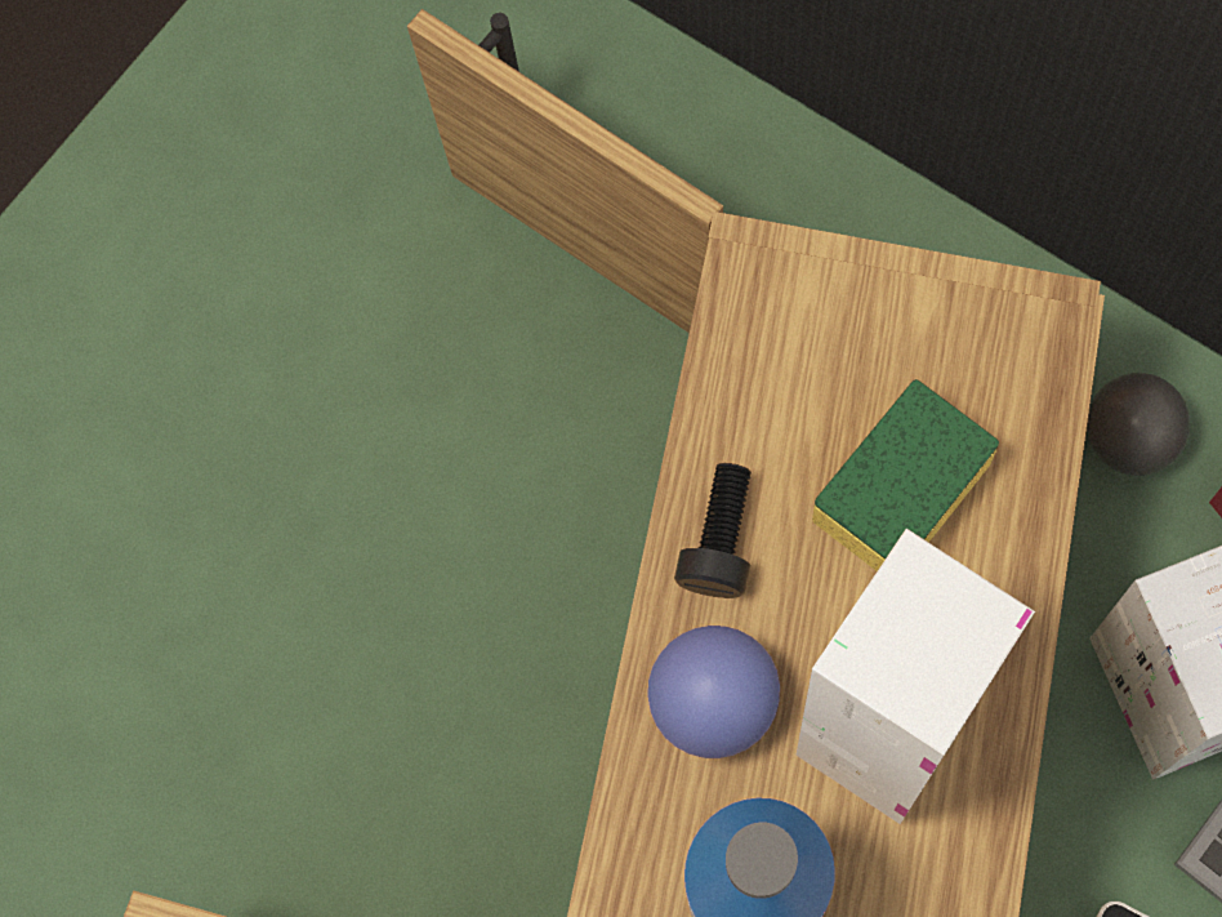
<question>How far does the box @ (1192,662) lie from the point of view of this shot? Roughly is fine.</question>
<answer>Approx. 114 cm</answer>
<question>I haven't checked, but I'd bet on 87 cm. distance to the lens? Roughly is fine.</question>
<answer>Approx. 114 cm</answer>
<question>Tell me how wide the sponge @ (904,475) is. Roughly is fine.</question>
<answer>Approx. 6 cm</answer>
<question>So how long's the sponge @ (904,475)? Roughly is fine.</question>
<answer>Approx. 9 cm</answer>
